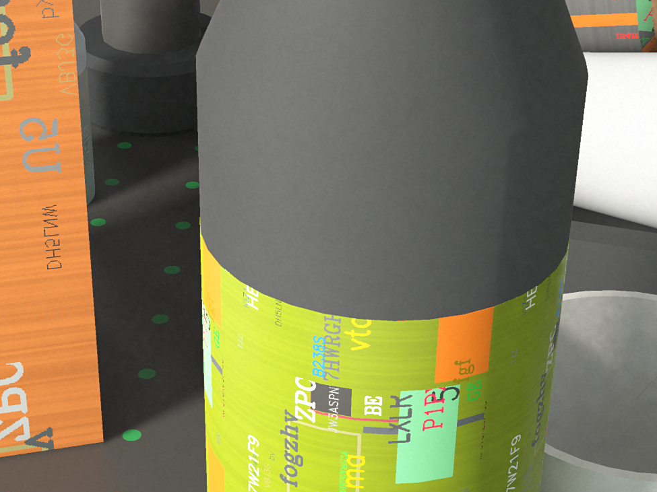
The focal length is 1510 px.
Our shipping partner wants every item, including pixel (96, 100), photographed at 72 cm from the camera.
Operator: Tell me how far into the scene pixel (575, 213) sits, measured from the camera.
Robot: 61.6 cm, roughly.
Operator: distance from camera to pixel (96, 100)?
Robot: 66.8 cm.
